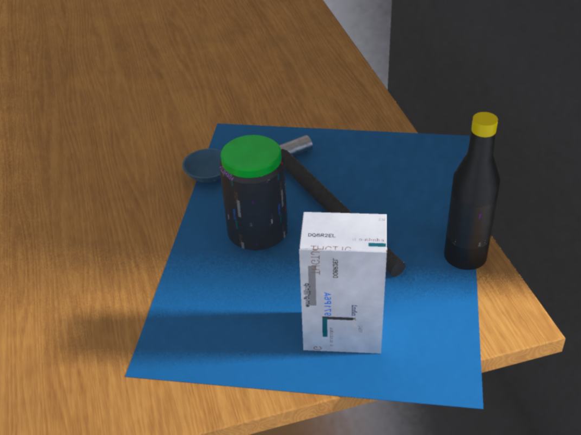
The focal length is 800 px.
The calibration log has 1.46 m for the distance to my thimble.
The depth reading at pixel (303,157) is 1.313 m.
